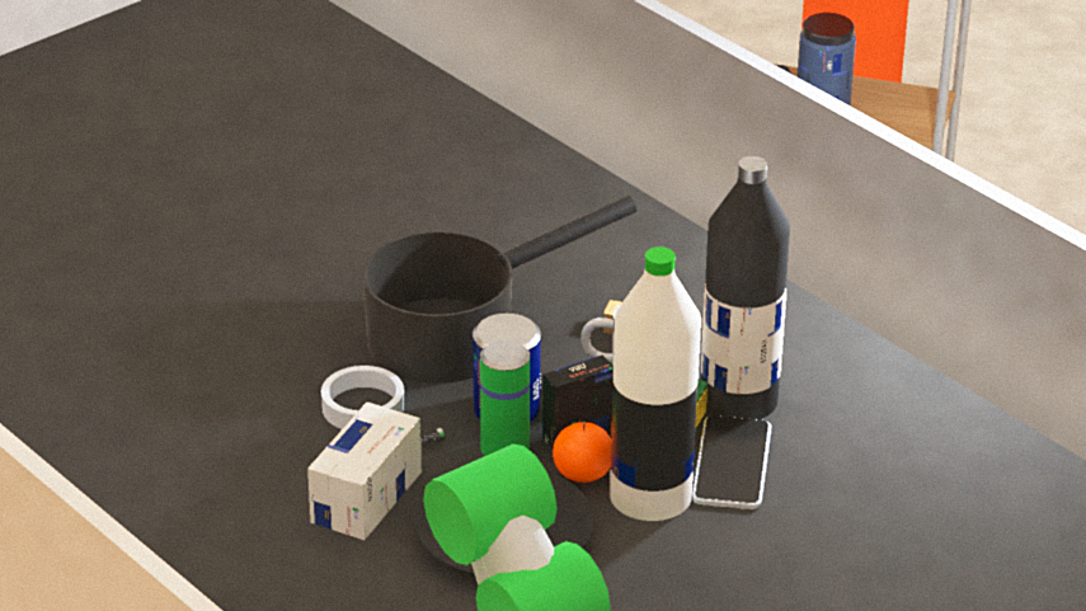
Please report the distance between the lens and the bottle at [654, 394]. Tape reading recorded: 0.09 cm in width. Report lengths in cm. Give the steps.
0.09 cm can't be right, so I'll go by the picture.
True span ≈ 8.5 cm
Opposite edges: (613, 381), (696, 385)
Span in pixels = √((696 - 613)² + (385 - 381)²) = 83 px
Focal length ≈ 2950 px
Distance = focal length · true span / span in pixels = 2950 · 8.5 / 83 = 302.1 cm
